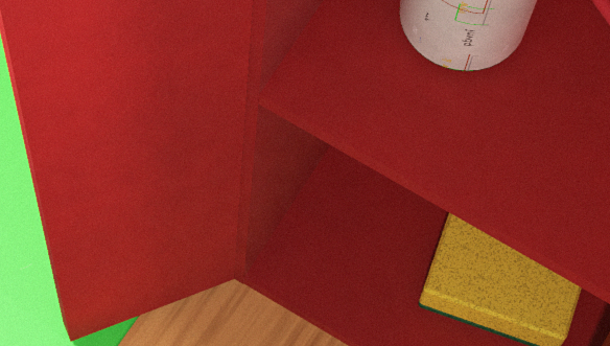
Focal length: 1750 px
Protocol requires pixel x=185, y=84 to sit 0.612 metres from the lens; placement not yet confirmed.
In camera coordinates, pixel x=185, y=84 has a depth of 0.853 metres.
